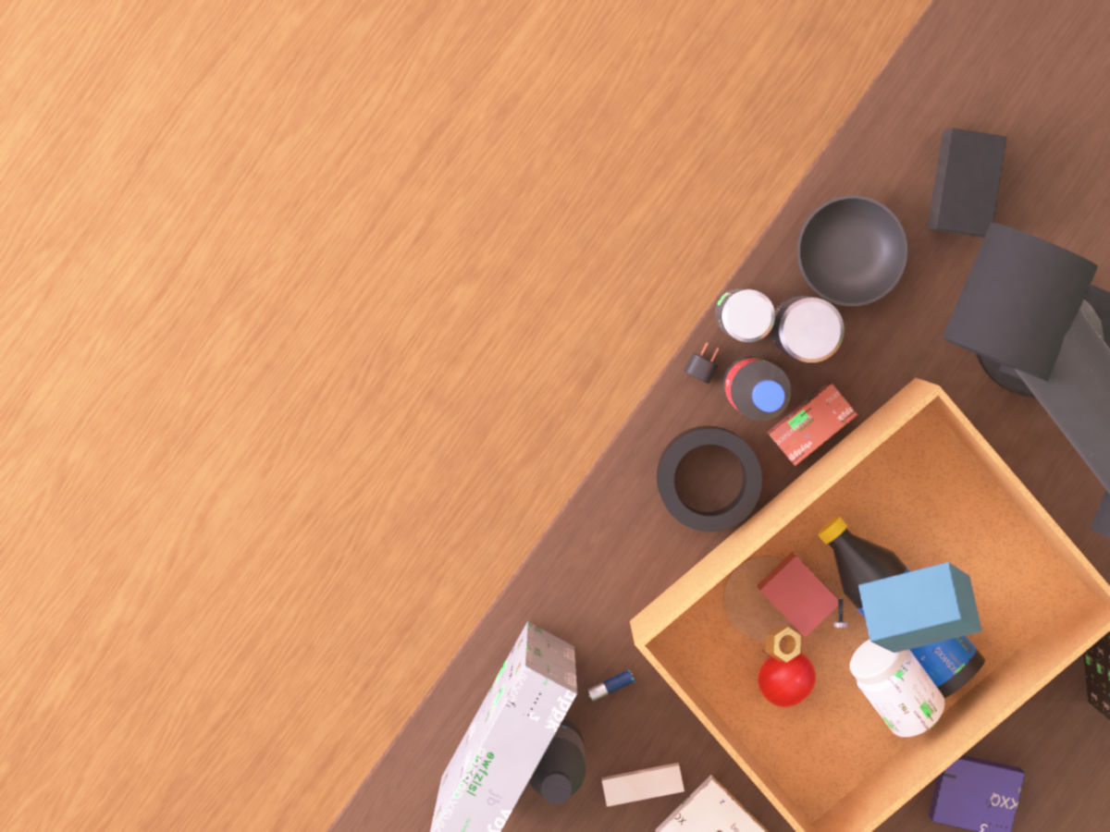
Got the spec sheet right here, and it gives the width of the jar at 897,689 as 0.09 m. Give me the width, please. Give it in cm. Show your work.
True size ≈ 9.0 cm, as given
Answer: 9.0 cm
